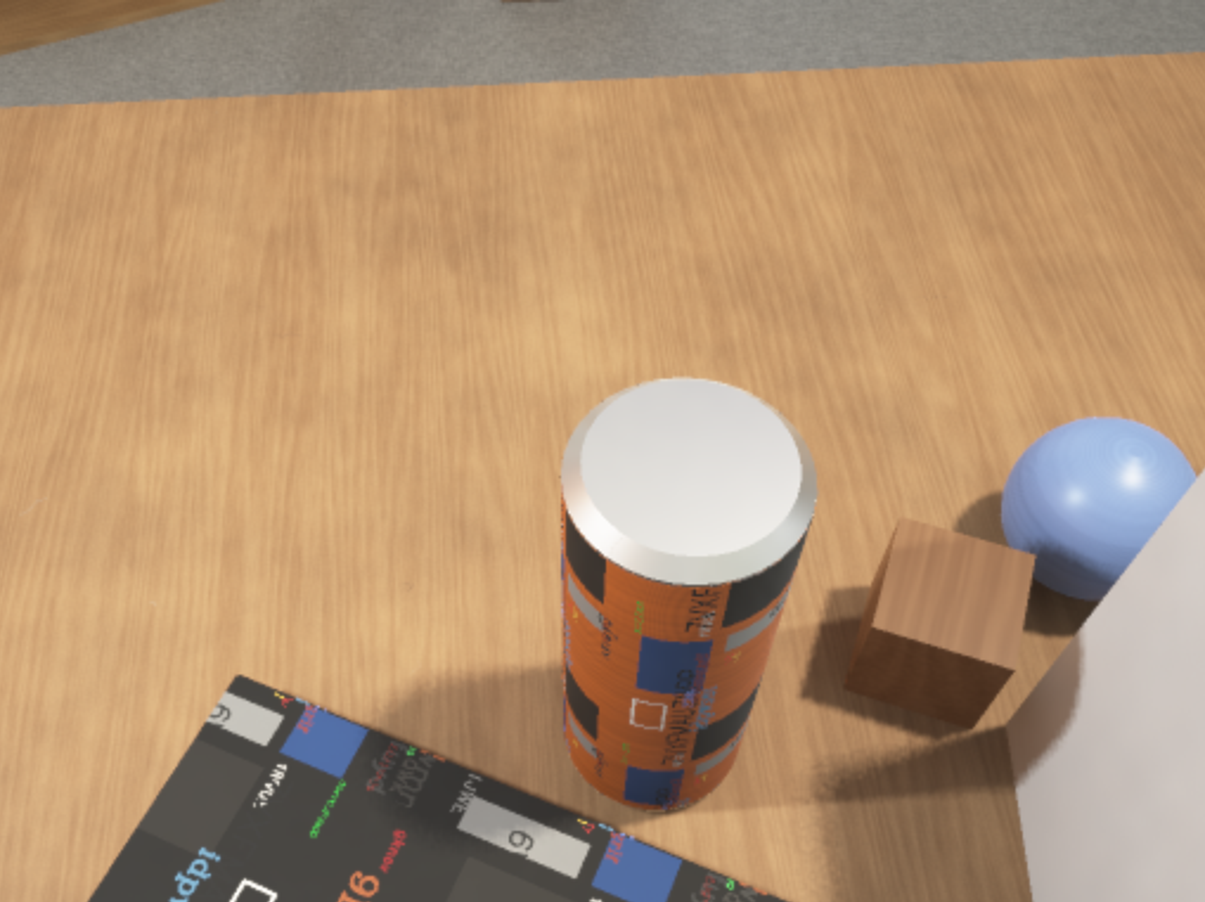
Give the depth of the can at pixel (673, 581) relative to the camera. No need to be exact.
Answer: 0.22 m.
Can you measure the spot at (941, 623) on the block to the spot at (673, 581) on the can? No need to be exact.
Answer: 0.13 m.
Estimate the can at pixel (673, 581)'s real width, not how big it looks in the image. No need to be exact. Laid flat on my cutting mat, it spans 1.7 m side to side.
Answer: About 0.05 m, going by the photo. Is 1.7 m a typo?
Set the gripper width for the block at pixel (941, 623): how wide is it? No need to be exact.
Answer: 0.04 m.
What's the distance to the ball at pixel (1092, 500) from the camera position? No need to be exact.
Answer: 0.33 m.
